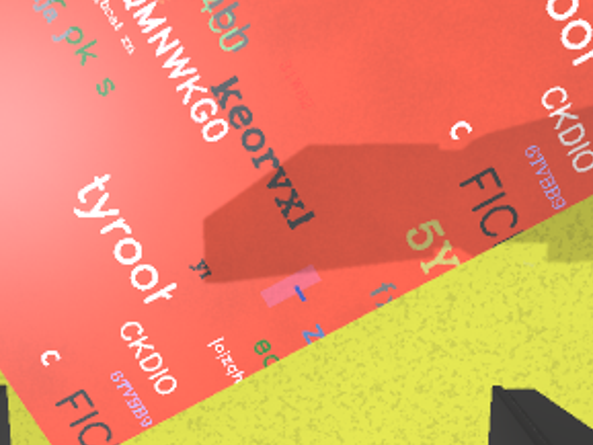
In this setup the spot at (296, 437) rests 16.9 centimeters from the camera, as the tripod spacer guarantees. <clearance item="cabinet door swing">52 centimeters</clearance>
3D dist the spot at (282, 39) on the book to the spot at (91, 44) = 3.3 centimeters
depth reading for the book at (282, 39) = 14.1 centimeters
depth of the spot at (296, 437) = 16.9 centimeters
